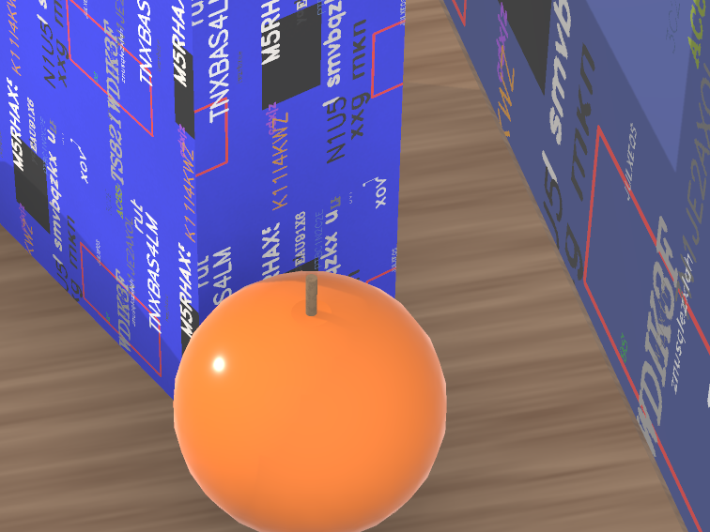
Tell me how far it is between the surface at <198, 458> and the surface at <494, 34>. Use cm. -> 35.2
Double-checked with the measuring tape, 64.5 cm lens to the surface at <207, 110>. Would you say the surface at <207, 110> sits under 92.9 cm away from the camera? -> Yes
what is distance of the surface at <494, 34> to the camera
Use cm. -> 98
